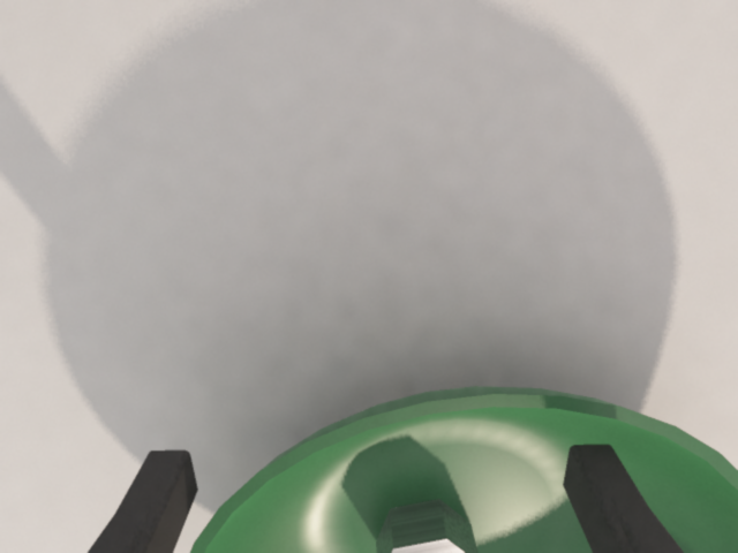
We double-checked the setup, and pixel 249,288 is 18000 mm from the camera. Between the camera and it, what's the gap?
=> That 18000 mm doesn't fit this picture. I'd estimate 123 mm.
